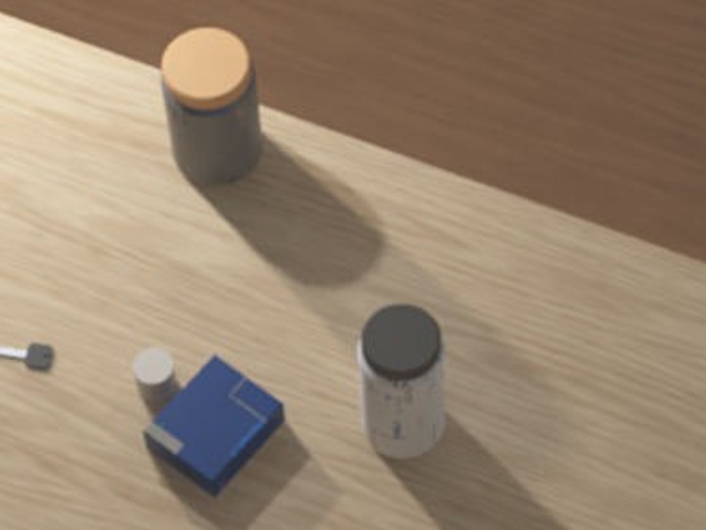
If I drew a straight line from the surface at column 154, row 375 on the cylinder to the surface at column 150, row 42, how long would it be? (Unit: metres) Measured in 3D, the distance from the surface at column 154, row 375 on the cylinder to the surface at column 150, row 42 is 1.17 m.
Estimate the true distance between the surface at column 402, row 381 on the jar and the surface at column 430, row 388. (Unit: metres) The segment joining the surface at column 402, row 381 on the jar and the surface at column 430, row 388 has a length of 0.03 m.
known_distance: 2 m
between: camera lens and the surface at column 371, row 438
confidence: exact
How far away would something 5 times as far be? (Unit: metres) That would be 10 m.
